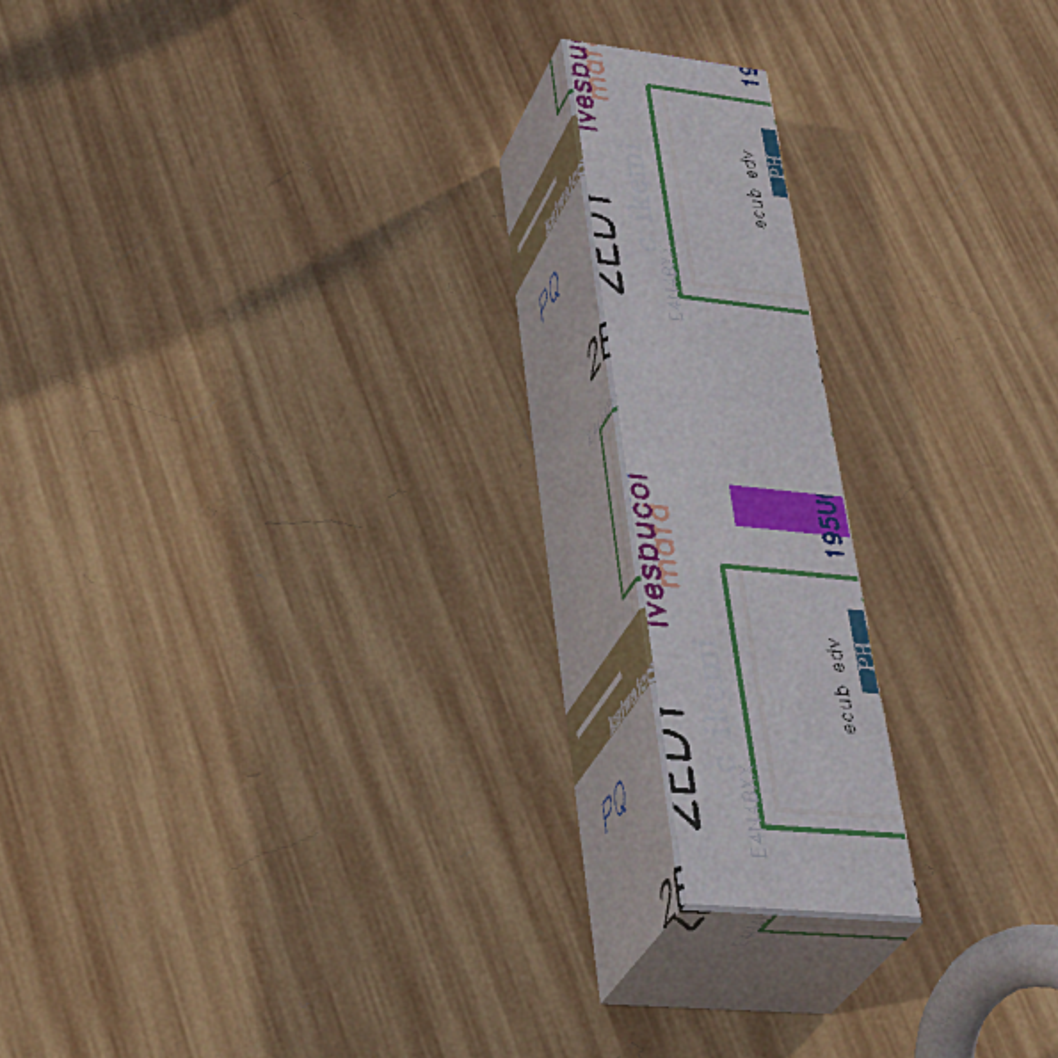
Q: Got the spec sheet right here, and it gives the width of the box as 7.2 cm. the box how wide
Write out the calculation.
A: Actual size = 7.2 cm (your figure)
There's nothing to calculate: the width is 7.2 cm.
